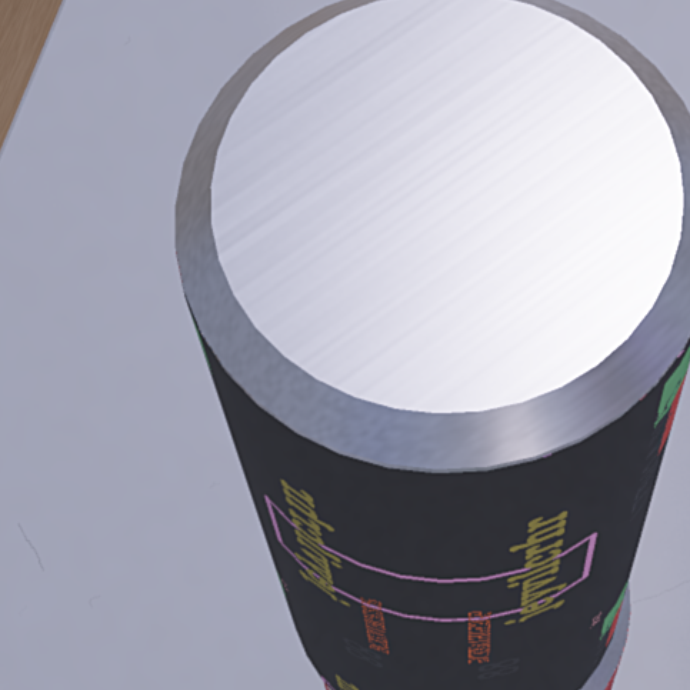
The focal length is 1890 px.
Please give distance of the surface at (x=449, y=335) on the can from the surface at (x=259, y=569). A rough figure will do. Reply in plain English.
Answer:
About 16 in, straight-line.
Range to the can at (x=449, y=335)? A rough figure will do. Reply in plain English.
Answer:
I'd estimate 7 in.
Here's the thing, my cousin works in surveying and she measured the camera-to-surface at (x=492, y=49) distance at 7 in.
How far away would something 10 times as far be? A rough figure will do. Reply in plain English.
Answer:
It works out to 70 in.
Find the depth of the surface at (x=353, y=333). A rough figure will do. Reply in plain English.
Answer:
The depth is 7 in.
